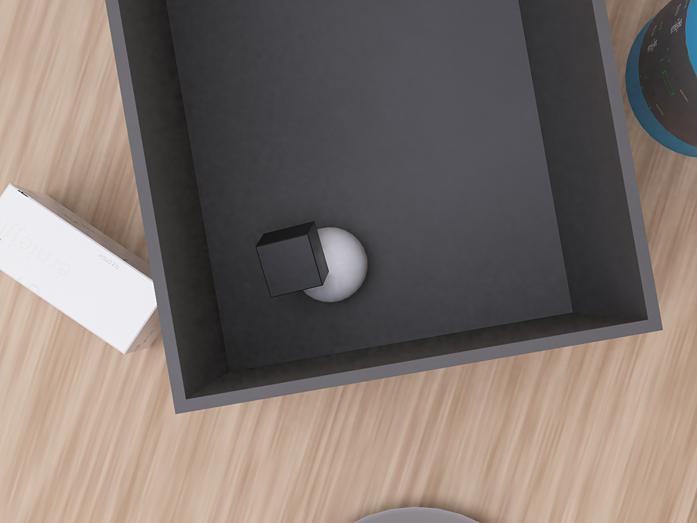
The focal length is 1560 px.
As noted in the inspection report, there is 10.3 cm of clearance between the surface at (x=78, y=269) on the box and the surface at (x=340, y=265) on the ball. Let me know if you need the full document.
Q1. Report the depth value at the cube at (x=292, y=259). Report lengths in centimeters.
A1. 58.5 cm from the camera.

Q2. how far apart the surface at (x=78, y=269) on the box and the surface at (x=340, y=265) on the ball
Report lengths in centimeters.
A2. It's 10.3 cm.

